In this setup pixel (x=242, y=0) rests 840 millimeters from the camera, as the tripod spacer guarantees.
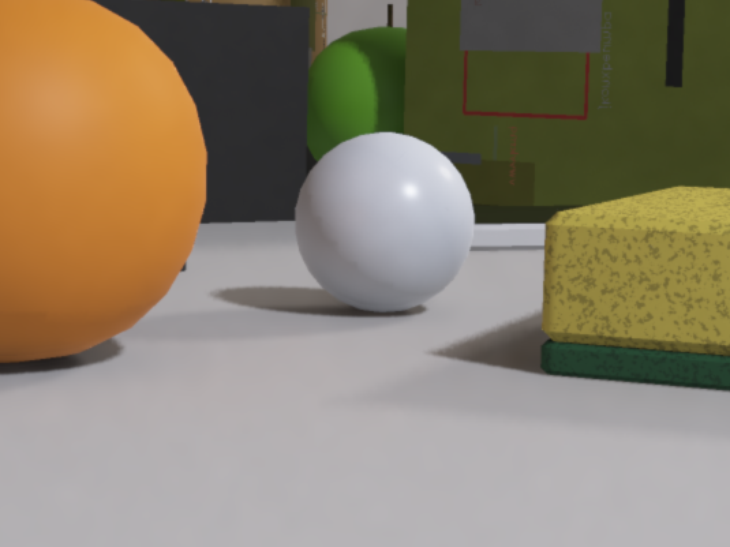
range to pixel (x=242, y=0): 840 millimeters
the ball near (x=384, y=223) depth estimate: 388 millimeters
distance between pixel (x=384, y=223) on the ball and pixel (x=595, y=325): 76 millimeters
